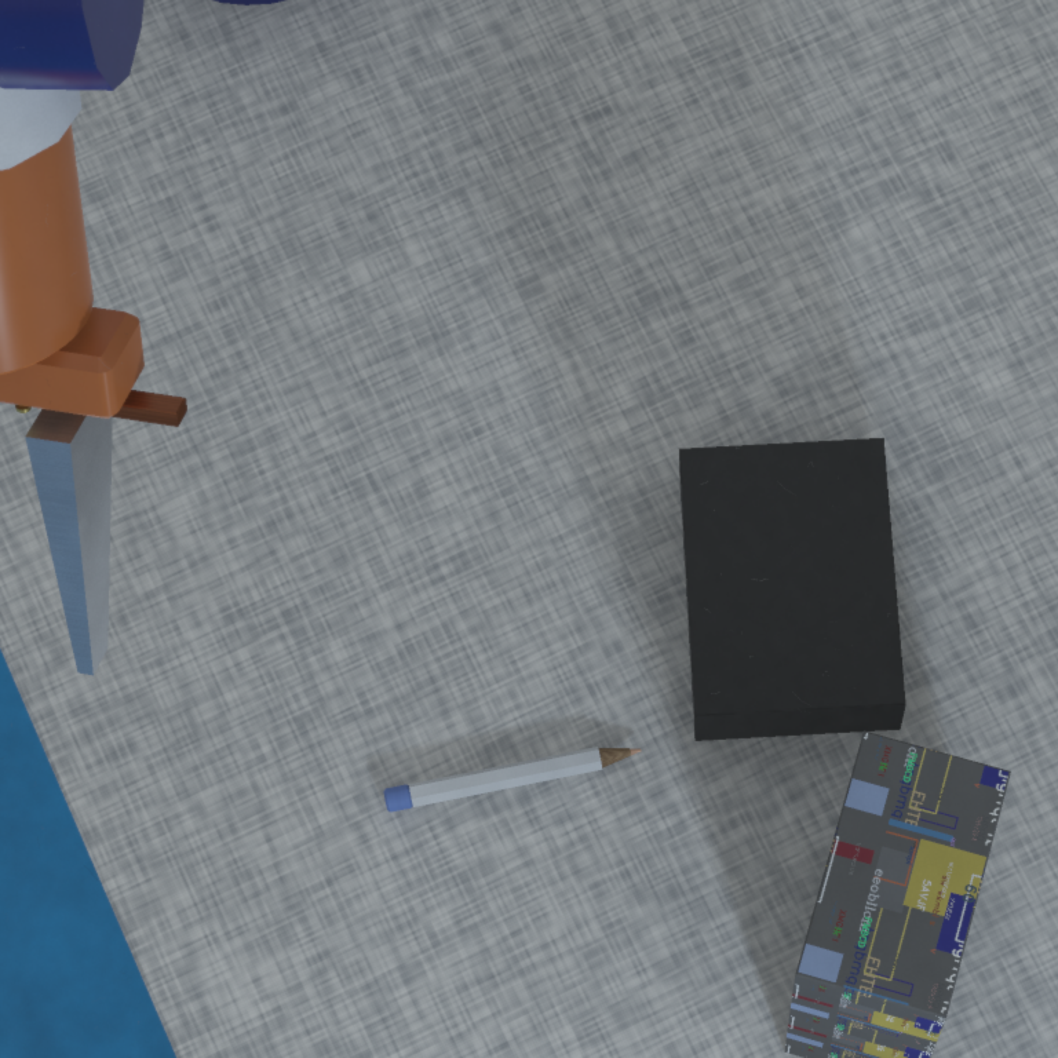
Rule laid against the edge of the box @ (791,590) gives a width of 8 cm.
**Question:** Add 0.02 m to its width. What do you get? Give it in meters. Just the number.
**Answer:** 0.1

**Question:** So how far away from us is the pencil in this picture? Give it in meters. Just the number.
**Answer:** 1.18

